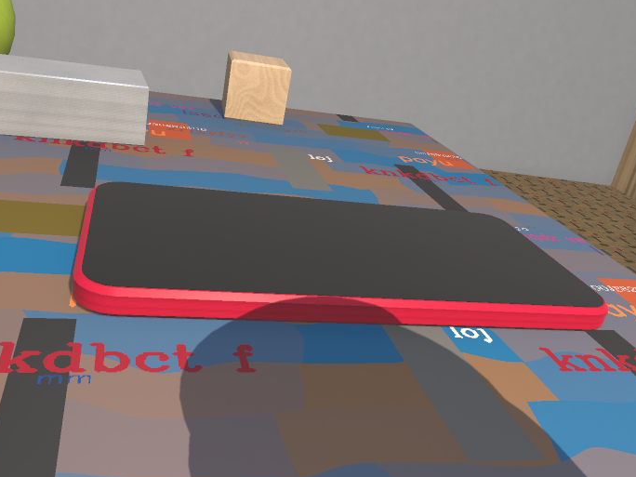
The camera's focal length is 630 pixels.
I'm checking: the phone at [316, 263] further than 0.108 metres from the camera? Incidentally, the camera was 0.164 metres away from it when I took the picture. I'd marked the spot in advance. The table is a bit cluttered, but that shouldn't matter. Yes.
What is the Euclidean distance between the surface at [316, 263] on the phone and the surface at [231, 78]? 0.174 metres.
